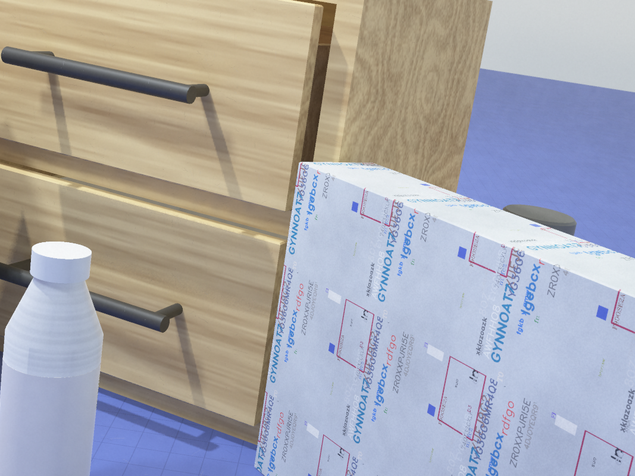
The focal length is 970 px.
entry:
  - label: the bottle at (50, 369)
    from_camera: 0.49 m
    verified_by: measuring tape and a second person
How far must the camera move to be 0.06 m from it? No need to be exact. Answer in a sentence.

That comes to 0.43 m.

